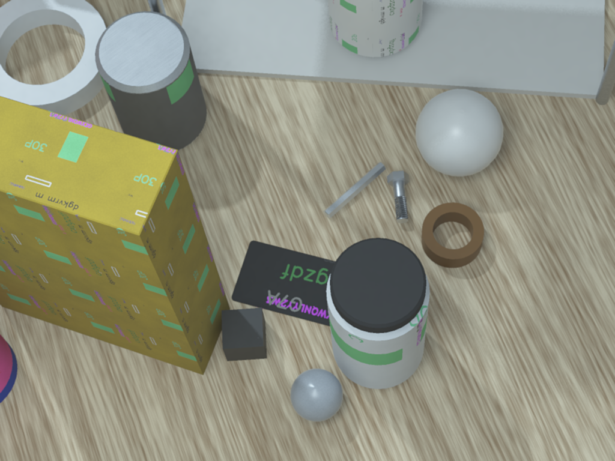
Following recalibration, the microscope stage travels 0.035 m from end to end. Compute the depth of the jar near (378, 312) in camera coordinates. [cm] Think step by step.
Real size: about 6.7 cm
Endpoints: (328, 313), (427, 313)
Apparent size = 427 - 328 = 99 px
Focal length: about 1220 px
Distance = focal length * real size / apparent size = 1220 * 6.7 / 99 = 82.6 cm
